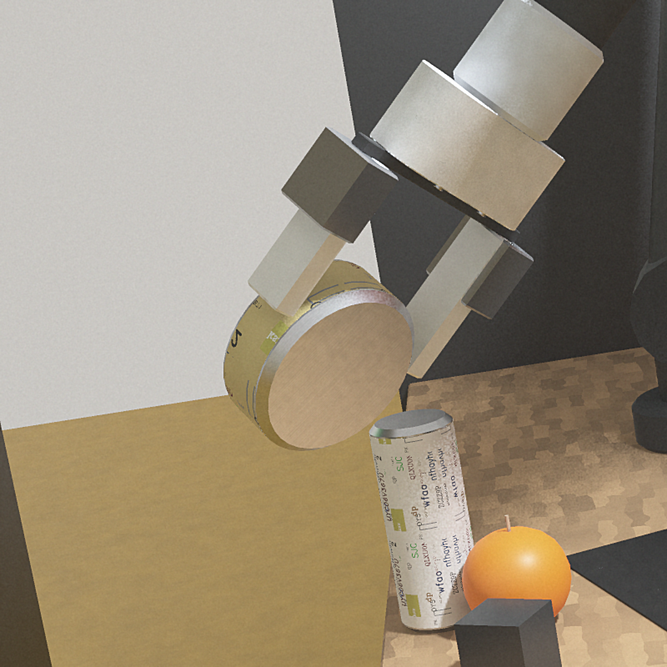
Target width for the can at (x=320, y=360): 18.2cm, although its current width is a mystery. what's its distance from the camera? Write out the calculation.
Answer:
Real size ≈ 8.3 cm
Opposite edges: (251, 421), (385, 288)
Size in pixels = sqrt((385 - 251)^2 + (421 - 288)^2) = 189 px
Focal length ≈ 2100 px
Depth = focal length * real size / size in pixels = 2100 * 8.3 / 189 = 92.2 cm
